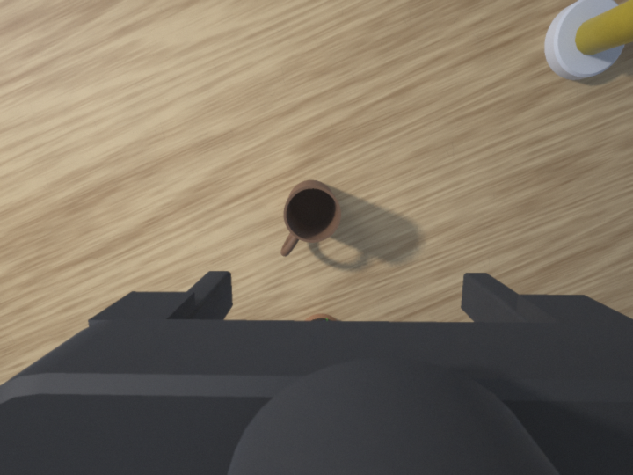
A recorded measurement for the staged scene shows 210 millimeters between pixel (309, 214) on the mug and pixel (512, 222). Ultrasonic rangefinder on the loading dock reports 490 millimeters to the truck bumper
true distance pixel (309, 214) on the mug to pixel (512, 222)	210 millimeters
